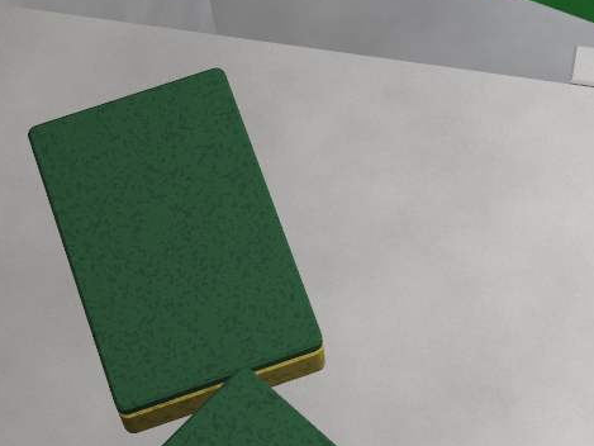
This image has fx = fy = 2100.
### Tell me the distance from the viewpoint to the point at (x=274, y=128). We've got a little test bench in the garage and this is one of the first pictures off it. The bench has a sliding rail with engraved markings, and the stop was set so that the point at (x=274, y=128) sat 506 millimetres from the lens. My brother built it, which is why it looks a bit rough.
The distance from the camera to the point at (x=274, y=128) is 506 millimetres.

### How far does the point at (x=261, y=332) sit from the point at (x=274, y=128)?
Between the point at (x=274, y=128) and the point at (x=261, y=332), the distance is 62 millimetres.

